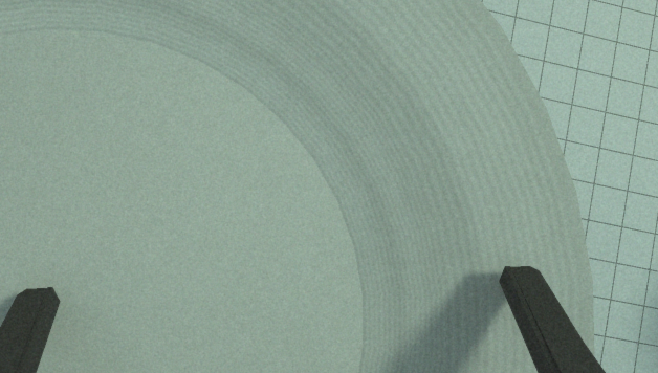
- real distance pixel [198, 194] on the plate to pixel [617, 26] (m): 0.11
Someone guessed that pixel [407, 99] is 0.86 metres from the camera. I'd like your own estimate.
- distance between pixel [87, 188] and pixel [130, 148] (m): 0.012
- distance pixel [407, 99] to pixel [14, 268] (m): 0.089
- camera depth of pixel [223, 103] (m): 0.114
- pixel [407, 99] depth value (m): 0.114
